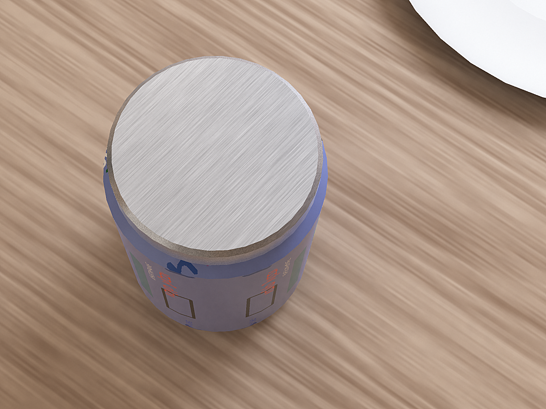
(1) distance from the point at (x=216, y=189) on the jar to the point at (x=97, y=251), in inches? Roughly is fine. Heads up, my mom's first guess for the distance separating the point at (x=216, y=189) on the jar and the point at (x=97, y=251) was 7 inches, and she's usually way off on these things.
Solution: ~6 inches
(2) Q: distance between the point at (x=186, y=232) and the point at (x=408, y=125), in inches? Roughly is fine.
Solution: ~8 inches
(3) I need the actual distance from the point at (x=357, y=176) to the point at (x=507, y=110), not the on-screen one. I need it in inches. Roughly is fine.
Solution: ~3 inches
